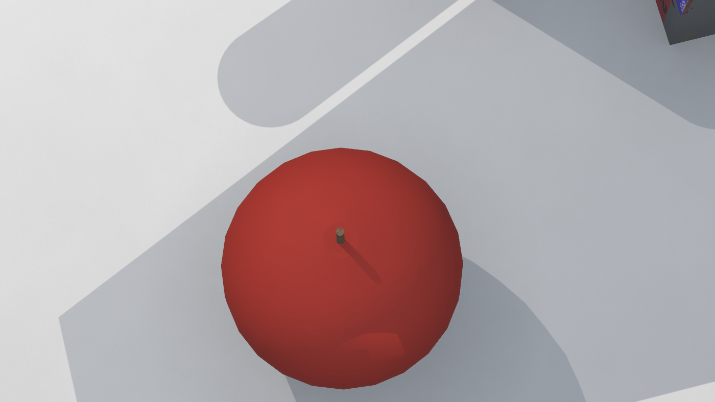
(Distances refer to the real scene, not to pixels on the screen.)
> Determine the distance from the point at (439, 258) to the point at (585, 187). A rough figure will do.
3 inches
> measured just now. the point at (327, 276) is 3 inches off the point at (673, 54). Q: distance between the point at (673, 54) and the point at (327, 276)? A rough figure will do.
3 inches
